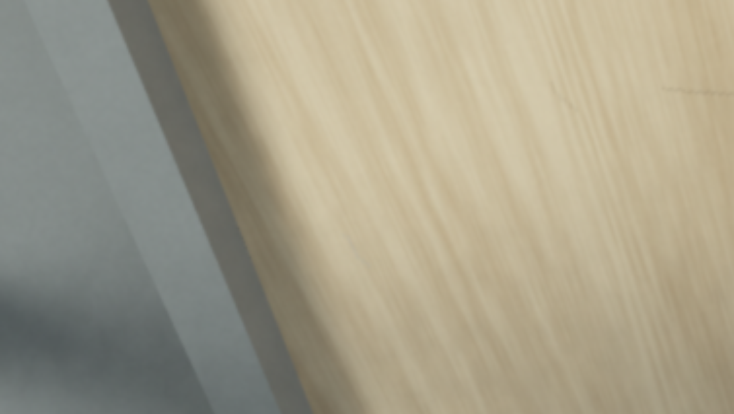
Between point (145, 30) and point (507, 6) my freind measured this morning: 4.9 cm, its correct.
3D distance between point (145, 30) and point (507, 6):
4.9 cm
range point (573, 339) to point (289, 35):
6.8 cm
